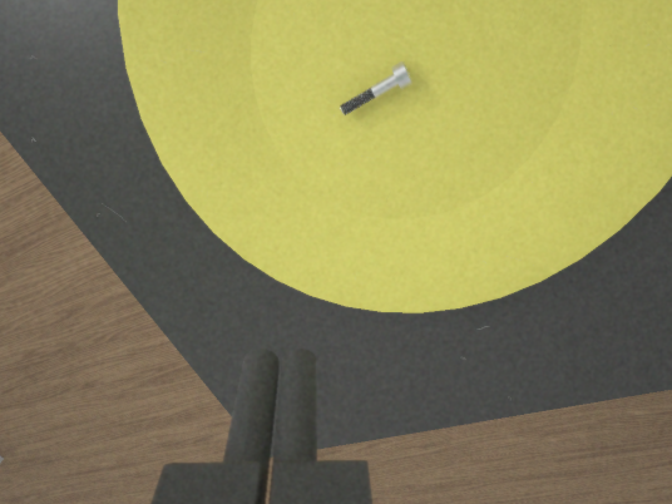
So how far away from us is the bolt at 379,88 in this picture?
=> 196 mm
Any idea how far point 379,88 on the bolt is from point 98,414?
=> 1893 mm
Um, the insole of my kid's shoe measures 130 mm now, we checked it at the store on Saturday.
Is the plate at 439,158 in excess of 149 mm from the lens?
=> yes
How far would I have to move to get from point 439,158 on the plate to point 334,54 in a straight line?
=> 74 mm
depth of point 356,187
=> 231 mm
